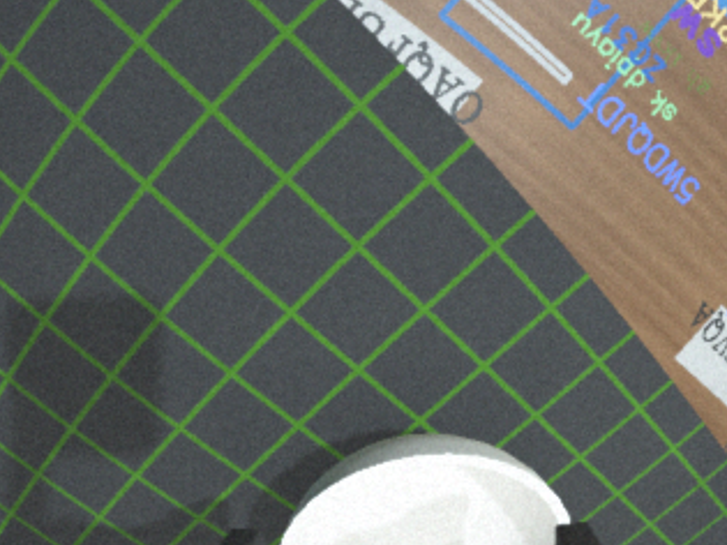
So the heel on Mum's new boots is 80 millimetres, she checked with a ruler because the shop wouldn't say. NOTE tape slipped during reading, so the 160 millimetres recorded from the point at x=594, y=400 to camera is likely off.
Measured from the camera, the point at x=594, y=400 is 185 millimetres away.
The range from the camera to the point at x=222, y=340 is 172 millimetres.
